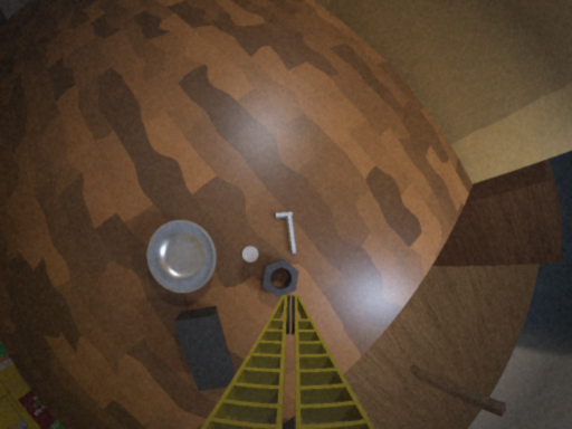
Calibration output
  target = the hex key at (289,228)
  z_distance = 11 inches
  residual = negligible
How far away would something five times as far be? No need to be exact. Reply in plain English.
That comes to 55 inches.
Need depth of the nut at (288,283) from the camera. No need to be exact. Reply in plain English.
It's 10 inches away.
